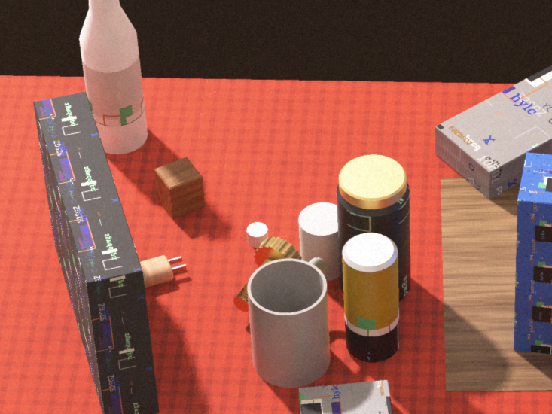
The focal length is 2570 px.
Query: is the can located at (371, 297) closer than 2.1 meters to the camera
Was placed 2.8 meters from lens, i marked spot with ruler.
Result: No
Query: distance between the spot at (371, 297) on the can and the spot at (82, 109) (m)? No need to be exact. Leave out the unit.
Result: 0.4
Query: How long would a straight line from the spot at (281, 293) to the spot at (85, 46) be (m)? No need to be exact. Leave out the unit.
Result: 0.4
